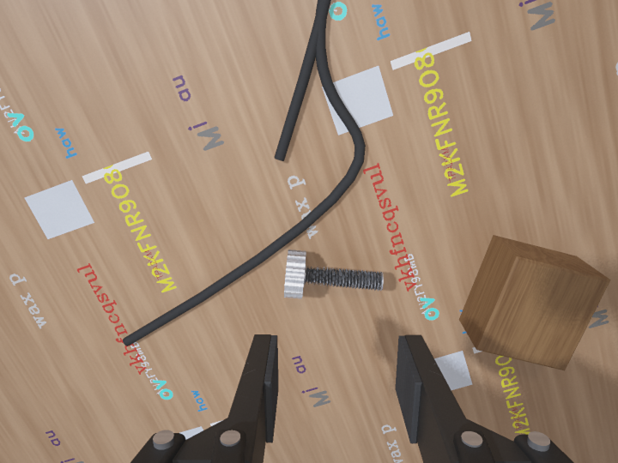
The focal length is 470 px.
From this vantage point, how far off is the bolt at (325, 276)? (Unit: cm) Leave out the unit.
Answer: 23.3
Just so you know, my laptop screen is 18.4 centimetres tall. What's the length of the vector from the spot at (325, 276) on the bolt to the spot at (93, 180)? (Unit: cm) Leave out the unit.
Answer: 12.5
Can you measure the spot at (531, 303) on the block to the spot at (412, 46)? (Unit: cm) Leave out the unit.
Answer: 12.9
